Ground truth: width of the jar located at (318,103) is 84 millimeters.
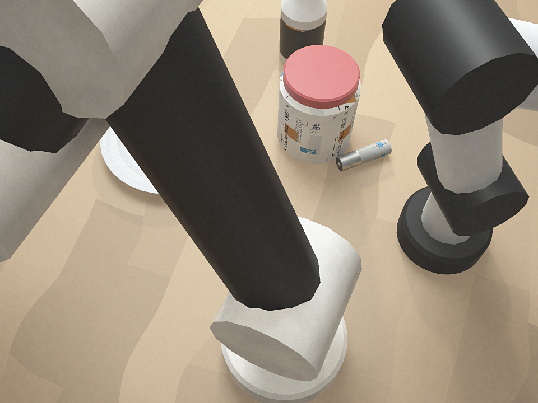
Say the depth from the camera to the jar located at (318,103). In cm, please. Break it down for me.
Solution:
Real size ~ 8.4 cm, as given
Edge pixels: (278, 102), (357, 106)
Size in the image = sqrt((357 - 278)**2 + (106 - 102)**2) = 79 px
Focal length ~ 590 px
Depth = focal length * real size / size in the image = 590 * 8.4 / 79 = 62.7 cm
